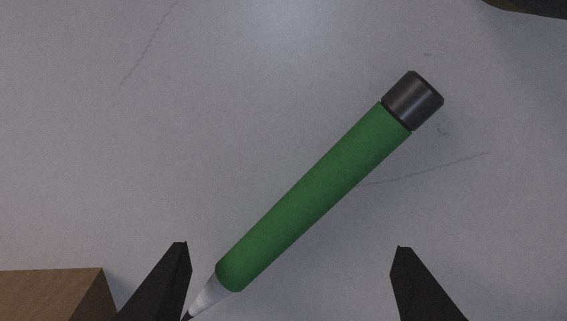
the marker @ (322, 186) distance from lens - 4.2 in
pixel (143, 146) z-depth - 4.6 in
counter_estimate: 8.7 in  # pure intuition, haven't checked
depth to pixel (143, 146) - 4.6 in
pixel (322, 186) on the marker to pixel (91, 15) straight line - 3.1 in
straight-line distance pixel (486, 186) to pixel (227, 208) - 3.4 in
